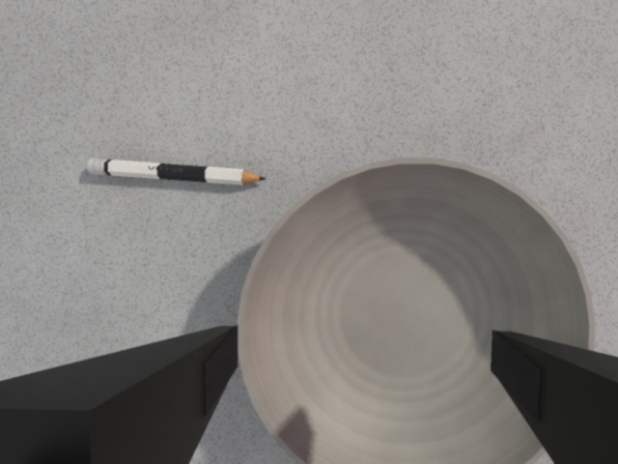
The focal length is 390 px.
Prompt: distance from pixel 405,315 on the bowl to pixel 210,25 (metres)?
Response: 0.219 metres

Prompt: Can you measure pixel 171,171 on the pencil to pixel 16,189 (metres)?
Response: 0.108 metres

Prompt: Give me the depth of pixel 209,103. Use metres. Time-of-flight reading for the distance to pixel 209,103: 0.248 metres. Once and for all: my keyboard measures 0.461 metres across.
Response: 0.248 metres

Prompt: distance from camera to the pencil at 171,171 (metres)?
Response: 0.244 metres

